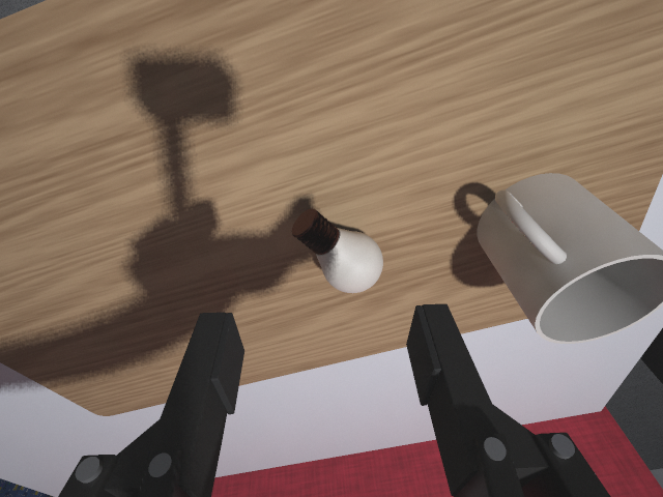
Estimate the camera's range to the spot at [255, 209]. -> 26.4 cm
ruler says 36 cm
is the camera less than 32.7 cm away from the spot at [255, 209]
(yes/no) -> No
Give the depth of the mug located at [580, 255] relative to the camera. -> 28.1 cm
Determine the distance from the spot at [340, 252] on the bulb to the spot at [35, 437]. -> 75.7 cm
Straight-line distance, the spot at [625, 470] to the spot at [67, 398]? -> 111 cm
